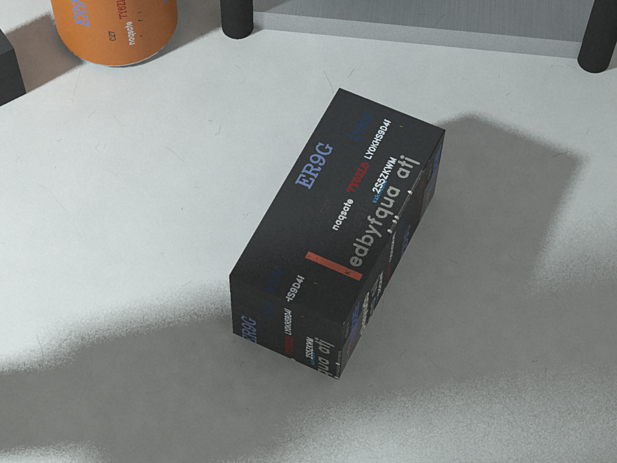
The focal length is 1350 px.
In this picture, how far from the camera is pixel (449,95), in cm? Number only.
80.7
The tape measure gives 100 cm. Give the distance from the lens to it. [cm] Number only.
100
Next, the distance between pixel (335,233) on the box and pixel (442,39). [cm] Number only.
24.1
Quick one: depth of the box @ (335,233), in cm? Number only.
84.3
